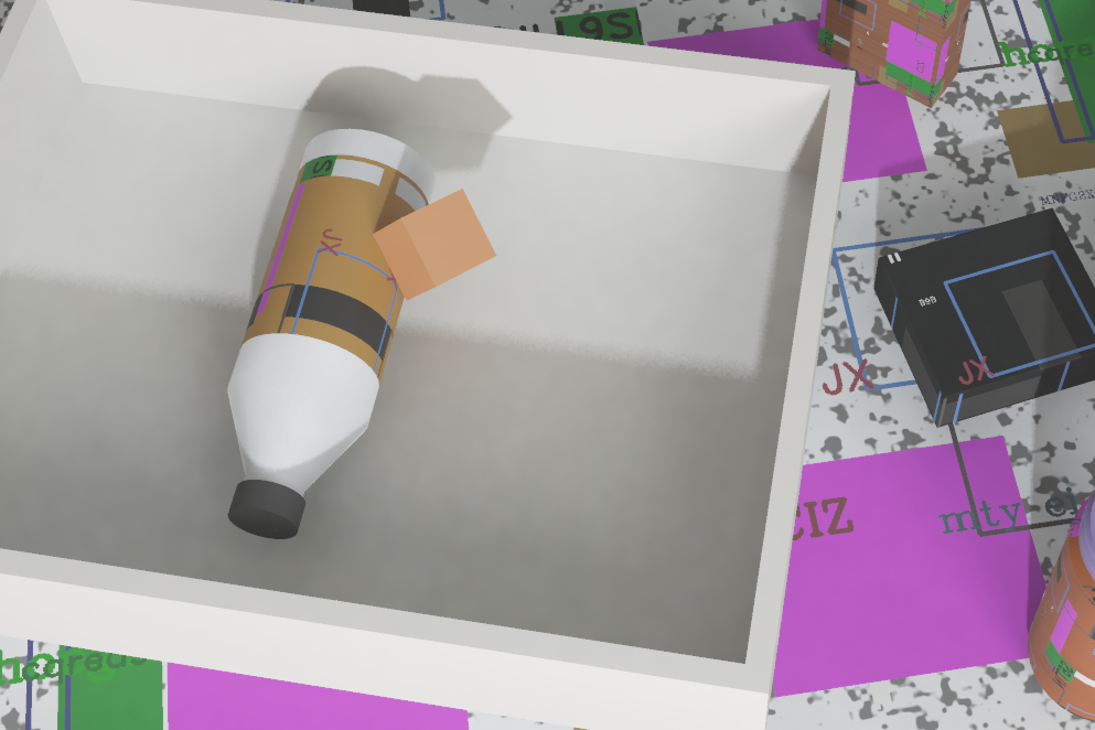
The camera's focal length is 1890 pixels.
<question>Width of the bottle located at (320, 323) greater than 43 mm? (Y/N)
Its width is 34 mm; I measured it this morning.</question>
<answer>N</answer>
